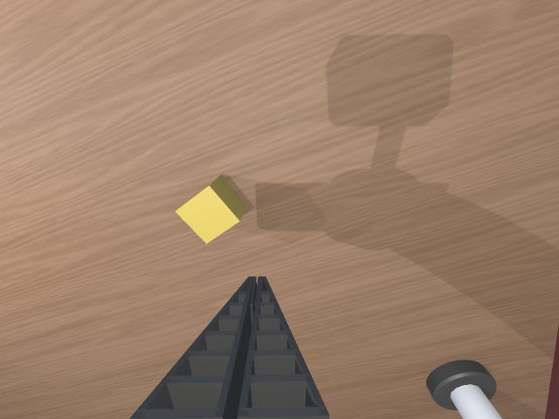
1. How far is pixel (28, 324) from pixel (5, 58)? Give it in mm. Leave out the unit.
335
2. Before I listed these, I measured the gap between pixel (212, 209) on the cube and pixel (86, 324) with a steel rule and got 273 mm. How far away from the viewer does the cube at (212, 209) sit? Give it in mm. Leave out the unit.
188
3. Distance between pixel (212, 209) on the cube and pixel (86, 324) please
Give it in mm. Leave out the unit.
273
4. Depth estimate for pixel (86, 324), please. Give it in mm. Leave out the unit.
295
